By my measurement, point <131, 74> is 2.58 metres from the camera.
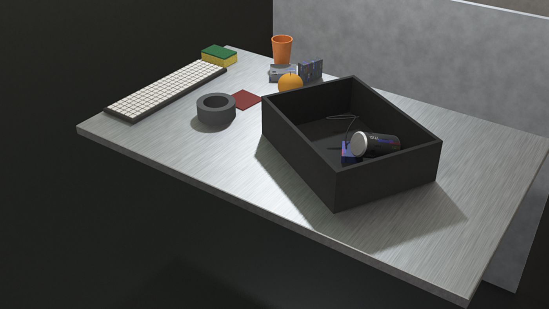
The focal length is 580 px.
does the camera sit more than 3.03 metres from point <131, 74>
no
